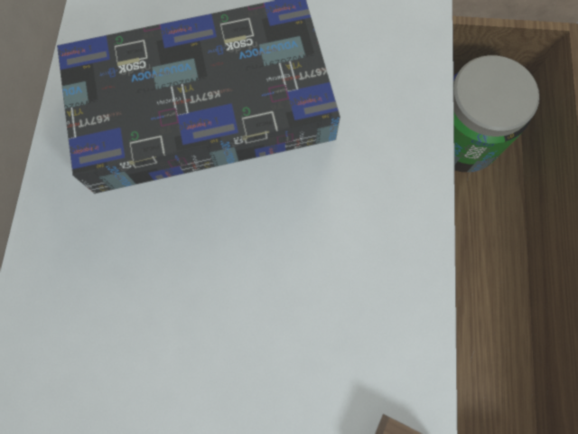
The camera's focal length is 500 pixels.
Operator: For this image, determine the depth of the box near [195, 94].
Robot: around 32.6 cm
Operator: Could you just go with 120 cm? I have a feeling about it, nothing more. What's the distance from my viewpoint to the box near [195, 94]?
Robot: around 32.6 cm
